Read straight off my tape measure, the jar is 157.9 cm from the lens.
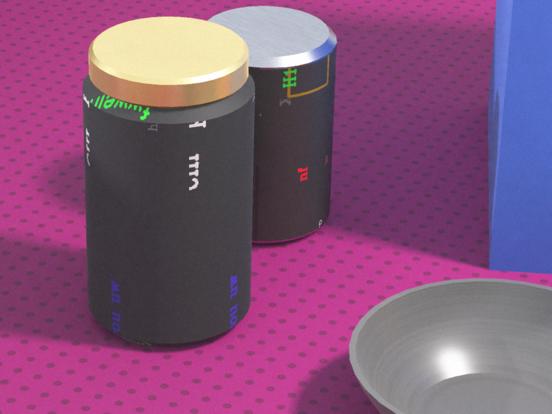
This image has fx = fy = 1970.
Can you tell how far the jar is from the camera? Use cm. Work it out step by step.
Depth ≈ 157.9 cm (as stated)
No estimate is needed, so the answer is 157.9 cm.
